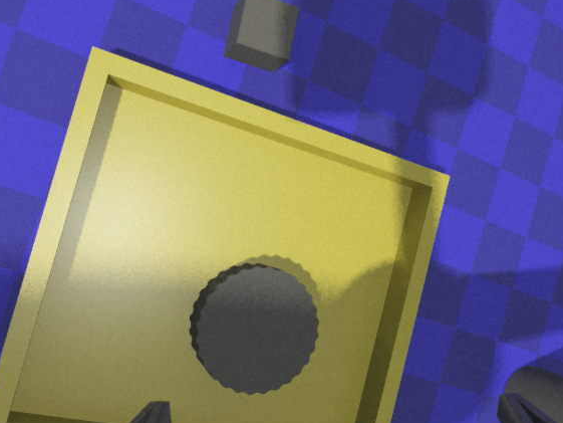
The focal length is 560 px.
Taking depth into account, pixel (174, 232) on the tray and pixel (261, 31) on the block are 81 mm apart.
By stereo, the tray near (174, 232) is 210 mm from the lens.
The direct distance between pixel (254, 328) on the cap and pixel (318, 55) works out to 114 mm.
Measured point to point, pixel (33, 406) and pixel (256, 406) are 81 mm apart.
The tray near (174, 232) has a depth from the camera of 210 mm.
